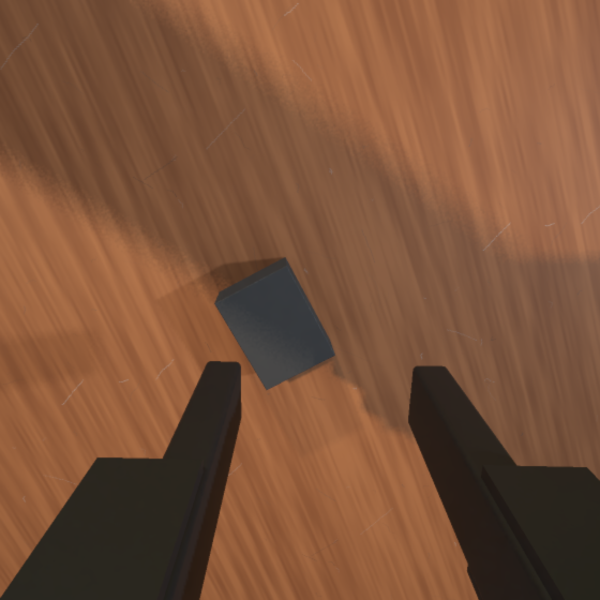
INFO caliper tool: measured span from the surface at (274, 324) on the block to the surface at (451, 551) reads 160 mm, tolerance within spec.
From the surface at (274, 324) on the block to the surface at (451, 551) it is 160 mm.
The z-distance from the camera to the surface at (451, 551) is 243 mm.
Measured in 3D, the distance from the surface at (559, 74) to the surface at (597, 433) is 166 mm.
